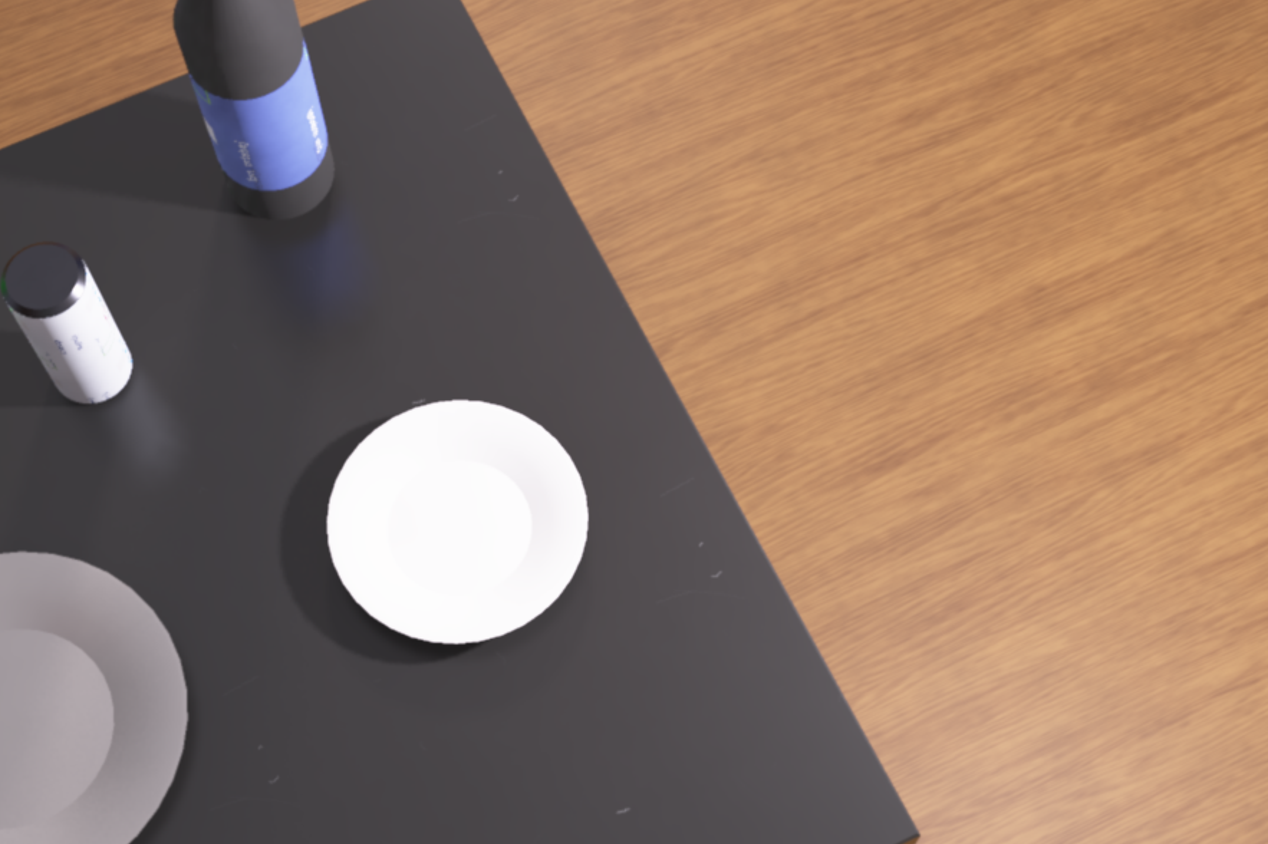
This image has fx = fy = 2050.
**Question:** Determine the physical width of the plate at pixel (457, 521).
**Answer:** Approximately 0.17 metres.

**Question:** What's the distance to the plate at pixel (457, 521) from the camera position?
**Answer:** Looks like 1.34 metres.

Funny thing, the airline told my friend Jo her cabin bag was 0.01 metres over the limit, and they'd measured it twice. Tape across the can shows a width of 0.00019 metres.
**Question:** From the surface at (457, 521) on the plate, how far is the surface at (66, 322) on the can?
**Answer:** 0.28 metres or so.

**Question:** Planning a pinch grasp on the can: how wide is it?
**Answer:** I think there's been a mix-up: it looks like 0.05 metres, not 0.00019 metres.

